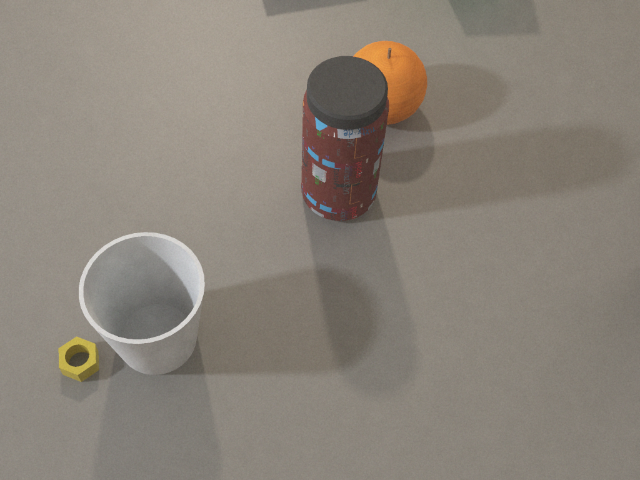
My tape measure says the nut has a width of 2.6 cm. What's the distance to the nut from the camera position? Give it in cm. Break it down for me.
Real span ≈ 2.6 cm, as given
Edges: (61, 370), (96, 347)
Span in pixels = √((96 − 61)² + (370 − 347)²) = 42 px
Focal length ≈ 940 px
Depth = focal length × real span / span in pixels = 940 × 2.6 / 42 = 58.2 cm
